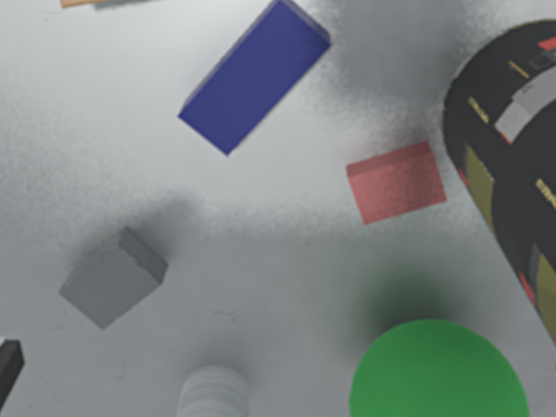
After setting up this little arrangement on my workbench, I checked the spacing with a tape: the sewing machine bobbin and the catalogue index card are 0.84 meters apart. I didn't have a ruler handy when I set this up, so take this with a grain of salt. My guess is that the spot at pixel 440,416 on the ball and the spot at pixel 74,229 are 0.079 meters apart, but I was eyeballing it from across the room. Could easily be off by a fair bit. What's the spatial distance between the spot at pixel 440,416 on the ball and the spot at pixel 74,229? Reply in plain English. Around 0.145 meters, point to point.
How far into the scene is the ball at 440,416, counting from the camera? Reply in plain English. I'd say 0.201 meters.
